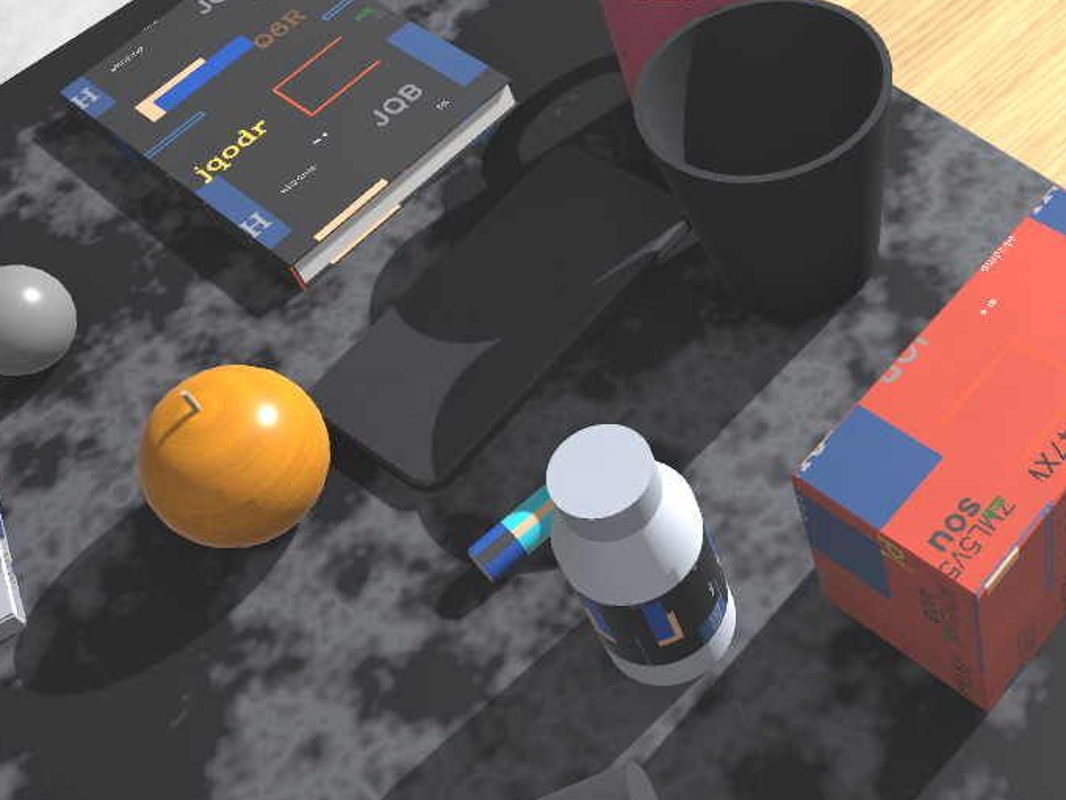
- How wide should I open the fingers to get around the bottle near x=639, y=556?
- Looks like 0.041 meters.
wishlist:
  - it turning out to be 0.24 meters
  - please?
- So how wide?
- 0.041 meters wide.
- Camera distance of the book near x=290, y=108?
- 0.648 meters.
